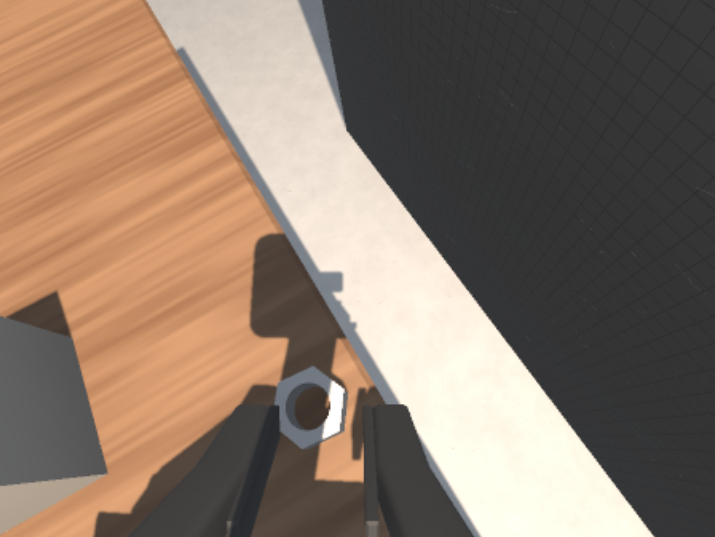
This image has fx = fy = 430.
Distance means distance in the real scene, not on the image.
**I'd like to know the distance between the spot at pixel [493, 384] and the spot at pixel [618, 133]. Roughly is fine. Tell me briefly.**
Looks like 65 cm.

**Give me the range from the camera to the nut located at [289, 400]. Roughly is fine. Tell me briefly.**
12 cm from the camera.

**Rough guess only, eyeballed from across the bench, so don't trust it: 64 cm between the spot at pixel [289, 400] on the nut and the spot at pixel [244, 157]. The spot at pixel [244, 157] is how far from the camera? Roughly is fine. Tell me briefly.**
120 cm, roughly.

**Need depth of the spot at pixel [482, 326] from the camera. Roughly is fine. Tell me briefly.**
About 96 cm from the camera.

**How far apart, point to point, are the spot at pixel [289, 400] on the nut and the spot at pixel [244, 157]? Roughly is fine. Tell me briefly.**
Around 117 cm.

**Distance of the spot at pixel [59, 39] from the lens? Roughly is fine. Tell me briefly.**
Around 20 cm.

